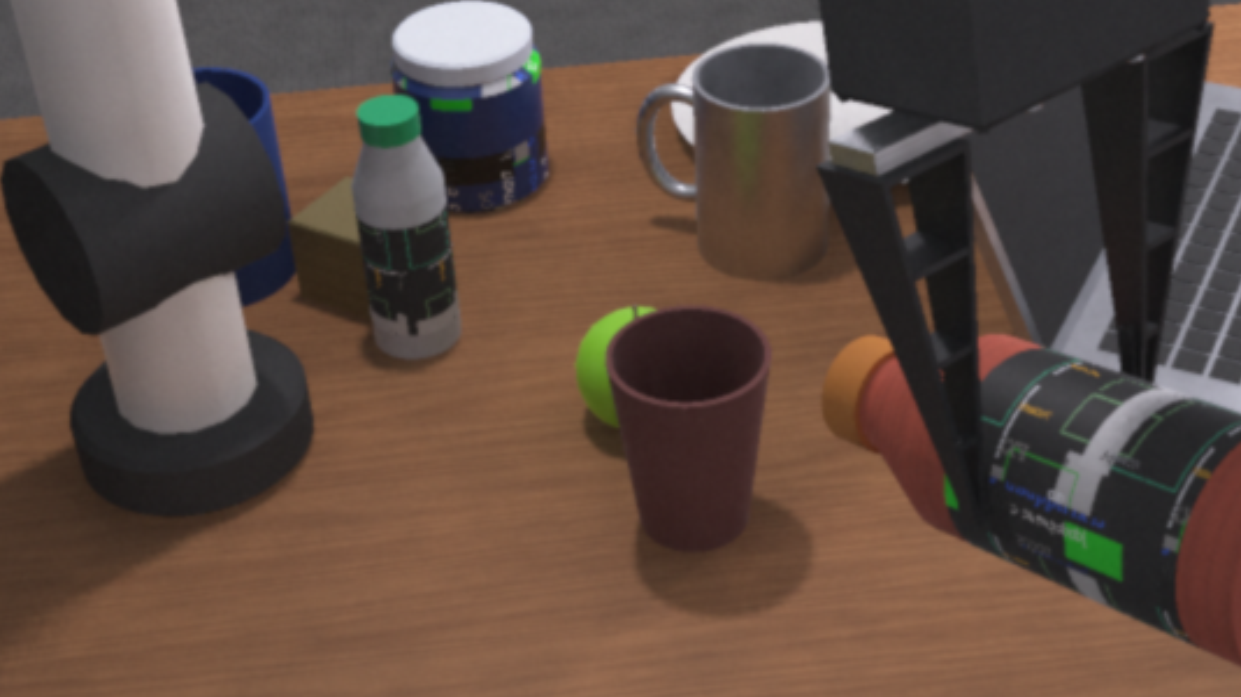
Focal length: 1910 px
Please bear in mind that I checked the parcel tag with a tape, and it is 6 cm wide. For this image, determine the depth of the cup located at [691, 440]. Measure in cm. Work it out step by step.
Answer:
Actual size ≈ 6.2 cm
Edge pixels: (619, 418), (758, 437)
Size in the image = √((758 - 619)² + (437 - 418)²) = 140 px
Distance = focal length × actual size / size in the image = 1910 × 6.2 / 140 = 84.6 cm
